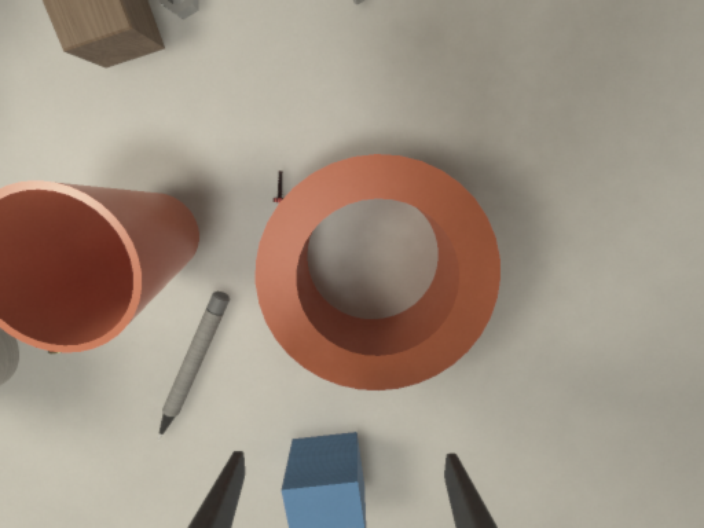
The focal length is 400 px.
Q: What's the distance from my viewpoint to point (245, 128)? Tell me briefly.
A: About 0.217 metres from the camera.
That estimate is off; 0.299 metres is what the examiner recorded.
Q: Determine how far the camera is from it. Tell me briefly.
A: 0.299 metres, as you mentioned.
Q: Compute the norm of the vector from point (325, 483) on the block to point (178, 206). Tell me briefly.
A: 0.235 metres
